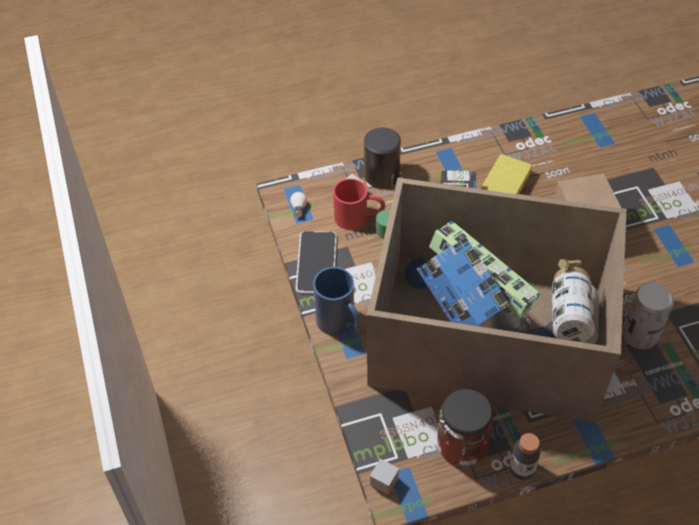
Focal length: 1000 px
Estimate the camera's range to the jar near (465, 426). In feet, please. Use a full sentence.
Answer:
In camera coordinates, the jar near (465, 426) has a depth of 5.2 feet.
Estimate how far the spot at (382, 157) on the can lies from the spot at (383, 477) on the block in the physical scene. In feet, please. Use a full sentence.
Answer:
As the crow flies, the spot at (383, 477) on the block to the spot at (382, 157) on the can is 2.2 feet.
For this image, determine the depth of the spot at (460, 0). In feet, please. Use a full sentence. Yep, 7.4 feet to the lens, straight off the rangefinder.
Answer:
The depth of the spot at (460, 0) is 7.4 feet.
